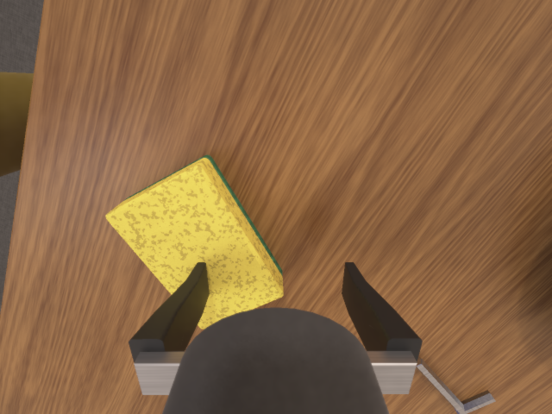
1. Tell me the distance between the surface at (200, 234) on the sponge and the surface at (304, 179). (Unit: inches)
2.7 inches
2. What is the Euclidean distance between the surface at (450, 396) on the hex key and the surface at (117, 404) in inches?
11.6 inches
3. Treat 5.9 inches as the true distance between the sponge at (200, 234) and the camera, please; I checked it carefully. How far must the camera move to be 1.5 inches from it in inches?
4.4 inches
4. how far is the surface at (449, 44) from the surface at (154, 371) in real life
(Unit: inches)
7.7 inches
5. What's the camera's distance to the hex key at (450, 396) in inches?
9.4 inches
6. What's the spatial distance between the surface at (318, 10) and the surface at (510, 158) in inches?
5.4 inches
